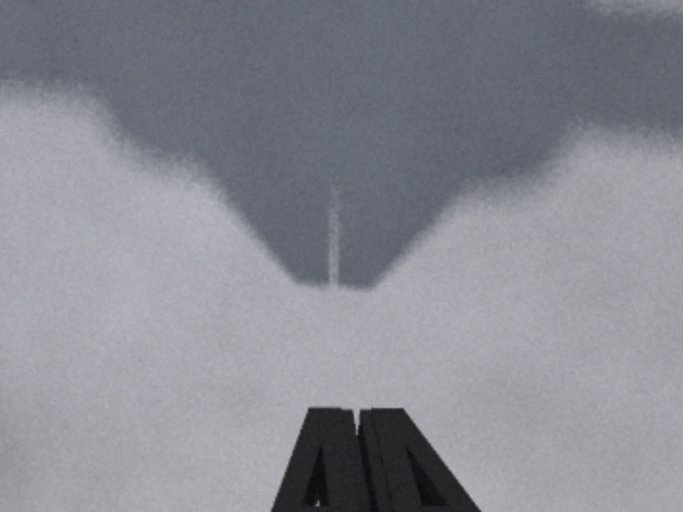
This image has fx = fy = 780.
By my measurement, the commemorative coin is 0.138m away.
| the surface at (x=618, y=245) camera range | 0.134m |
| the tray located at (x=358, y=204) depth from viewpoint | 0.133m |
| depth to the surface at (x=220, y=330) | 0.132m |
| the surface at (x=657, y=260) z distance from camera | 0.134m |
